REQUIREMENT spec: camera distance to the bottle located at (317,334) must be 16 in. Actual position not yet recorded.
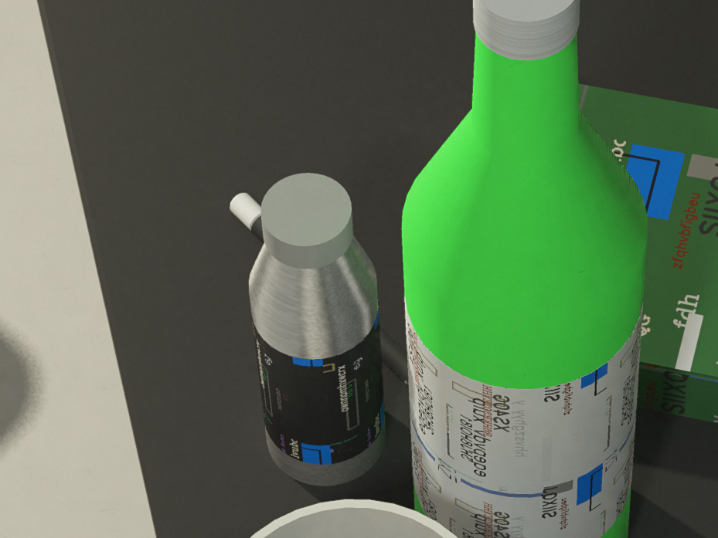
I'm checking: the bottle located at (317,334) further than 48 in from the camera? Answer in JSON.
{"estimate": false}
